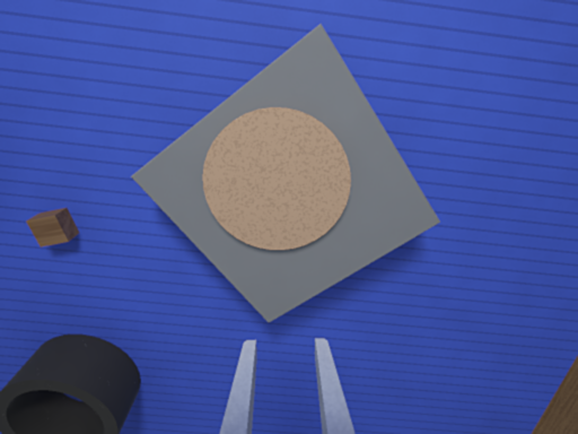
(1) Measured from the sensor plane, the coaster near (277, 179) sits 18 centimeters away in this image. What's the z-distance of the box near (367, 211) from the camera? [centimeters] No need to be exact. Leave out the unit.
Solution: 19
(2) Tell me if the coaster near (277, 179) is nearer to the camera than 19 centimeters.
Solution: Yes.
